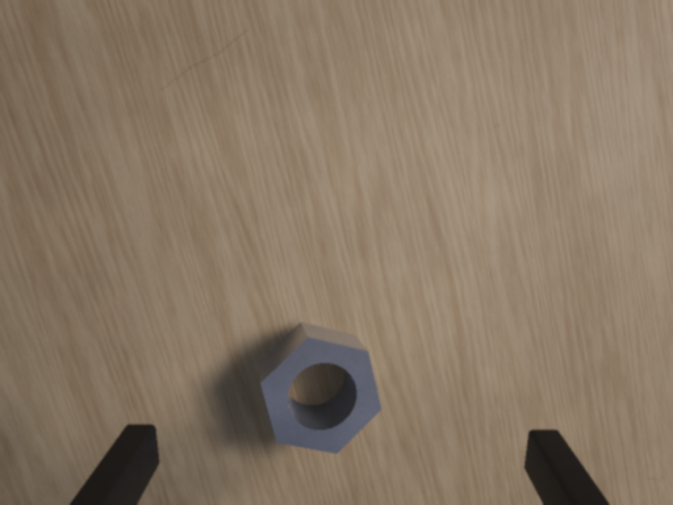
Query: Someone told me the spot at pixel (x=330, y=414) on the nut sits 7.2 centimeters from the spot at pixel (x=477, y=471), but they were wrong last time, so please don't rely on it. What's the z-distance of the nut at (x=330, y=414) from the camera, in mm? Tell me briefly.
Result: 177 millimeters from the camera.
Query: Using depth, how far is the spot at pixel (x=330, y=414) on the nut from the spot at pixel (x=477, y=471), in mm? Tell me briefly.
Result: Roughly 76 millimeters.
